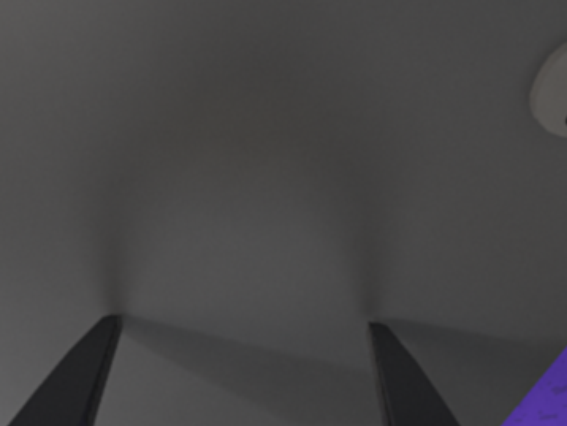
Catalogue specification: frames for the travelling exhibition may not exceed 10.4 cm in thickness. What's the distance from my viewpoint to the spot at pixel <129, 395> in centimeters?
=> 17.6 cm
